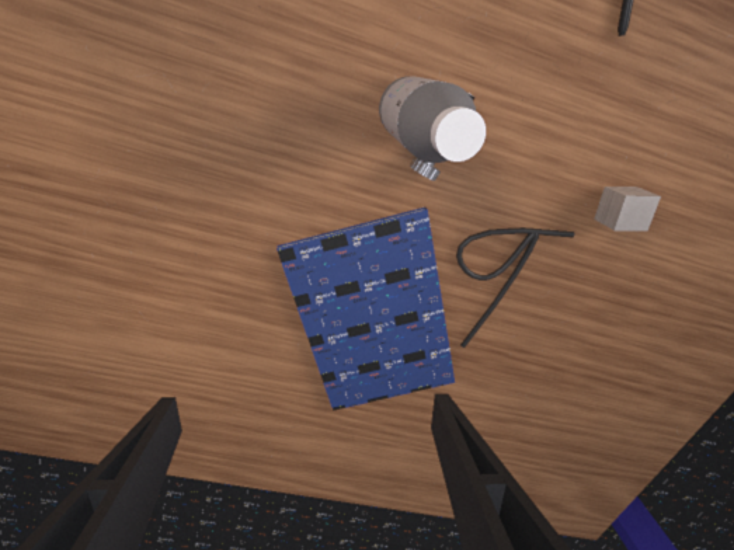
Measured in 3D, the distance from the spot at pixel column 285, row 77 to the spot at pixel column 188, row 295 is 24.7 centimeters.
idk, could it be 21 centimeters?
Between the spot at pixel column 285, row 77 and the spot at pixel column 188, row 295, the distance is 24.7 centimeters.
